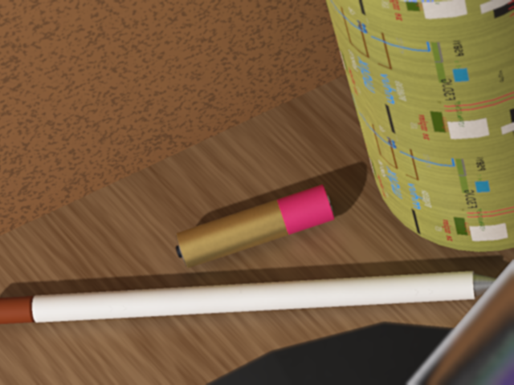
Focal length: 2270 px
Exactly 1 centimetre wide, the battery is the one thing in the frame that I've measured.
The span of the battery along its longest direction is 4.4 centimetres.
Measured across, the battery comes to 1 centimetre.
